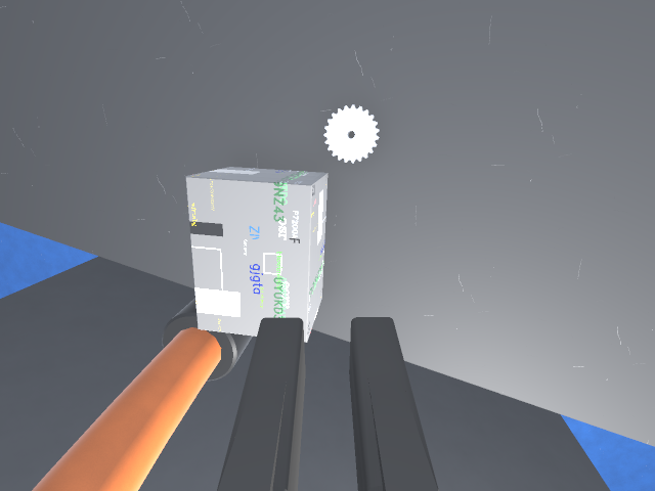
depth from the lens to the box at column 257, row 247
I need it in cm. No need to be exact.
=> 27 cm
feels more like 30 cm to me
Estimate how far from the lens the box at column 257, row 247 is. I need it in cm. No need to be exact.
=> 27 cm
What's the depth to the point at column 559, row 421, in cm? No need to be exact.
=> 86 cm
